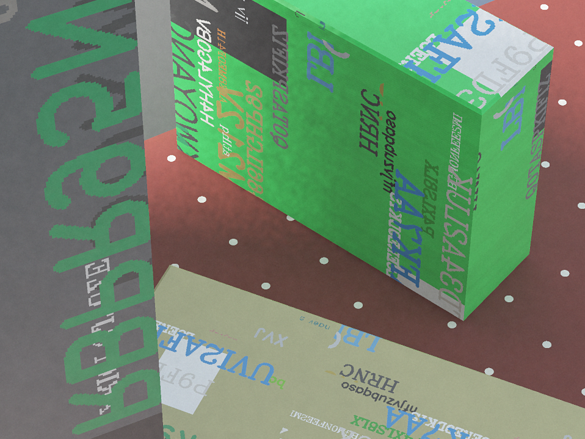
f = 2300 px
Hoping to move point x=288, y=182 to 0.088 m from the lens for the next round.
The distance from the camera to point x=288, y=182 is 0.584 m.
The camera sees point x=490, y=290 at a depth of 0.575 m.
